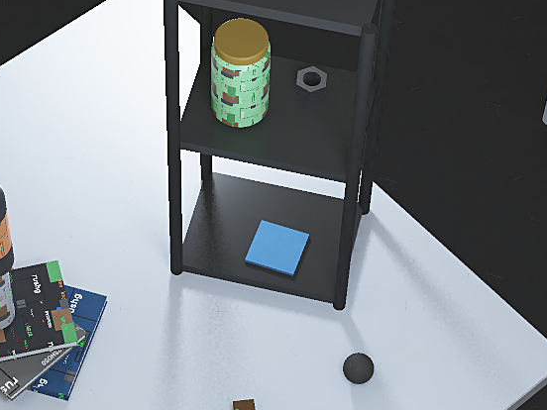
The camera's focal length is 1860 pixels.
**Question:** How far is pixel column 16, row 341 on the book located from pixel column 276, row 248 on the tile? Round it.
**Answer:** 0.4 m.

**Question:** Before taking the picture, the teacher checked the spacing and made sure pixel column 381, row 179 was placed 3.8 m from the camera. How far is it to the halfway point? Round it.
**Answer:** 1.9 m.

